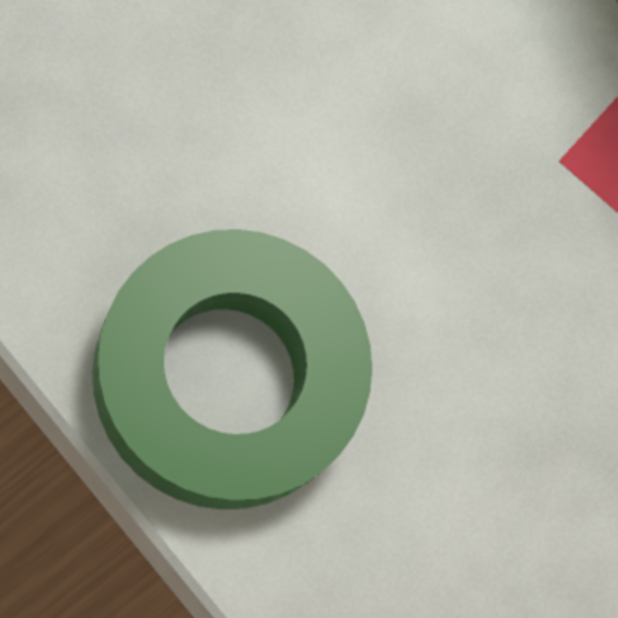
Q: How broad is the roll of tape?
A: 2.4 inches
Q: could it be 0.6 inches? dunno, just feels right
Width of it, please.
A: 2.4 inches
